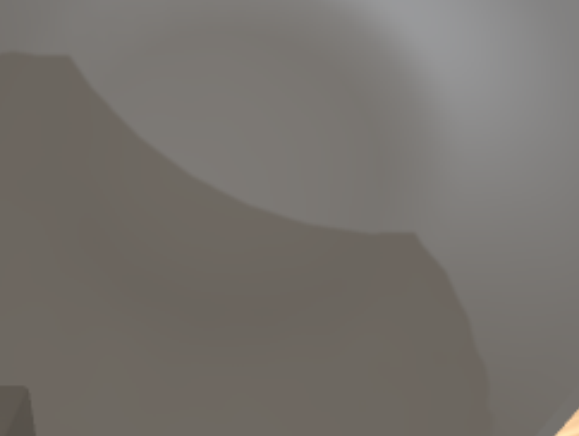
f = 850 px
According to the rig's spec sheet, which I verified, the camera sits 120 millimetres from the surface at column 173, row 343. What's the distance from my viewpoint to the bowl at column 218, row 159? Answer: 109 millimetres
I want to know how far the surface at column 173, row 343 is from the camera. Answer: 120 millimetres
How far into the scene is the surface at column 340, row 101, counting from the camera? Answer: 105 millimetres
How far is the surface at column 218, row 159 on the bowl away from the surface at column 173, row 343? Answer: 29 millimetres
